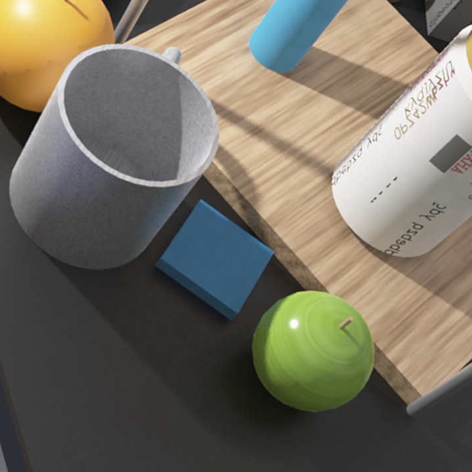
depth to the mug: 66 cm.
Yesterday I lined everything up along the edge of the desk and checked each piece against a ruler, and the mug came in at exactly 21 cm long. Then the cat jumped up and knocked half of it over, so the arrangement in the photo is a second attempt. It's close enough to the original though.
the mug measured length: 21 cm.
